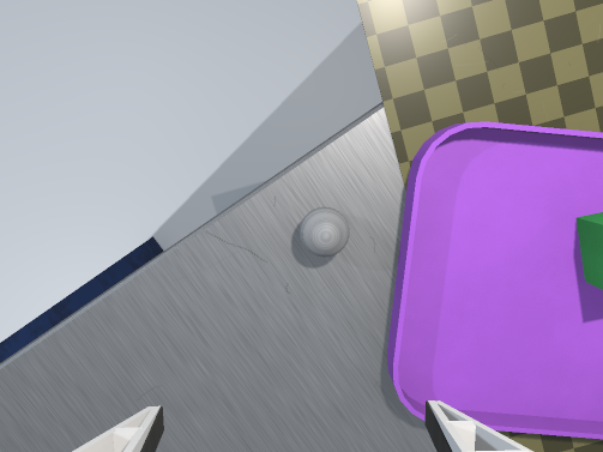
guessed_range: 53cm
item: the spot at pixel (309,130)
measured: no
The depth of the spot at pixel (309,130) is 117cm.
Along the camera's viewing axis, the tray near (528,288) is 29cm out.
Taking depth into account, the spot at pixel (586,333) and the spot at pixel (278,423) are 19cm apart.
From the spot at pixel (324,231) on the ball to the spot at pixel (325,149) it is 5cm.
